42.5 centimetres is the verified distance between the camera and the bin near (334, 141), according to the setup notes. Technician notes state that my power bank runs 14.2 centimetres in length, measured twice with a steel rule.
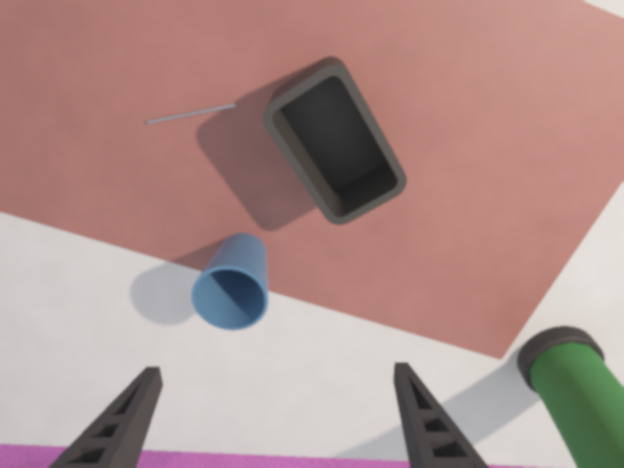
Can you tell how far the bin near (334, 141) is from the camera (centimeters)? 42.5 centimetres
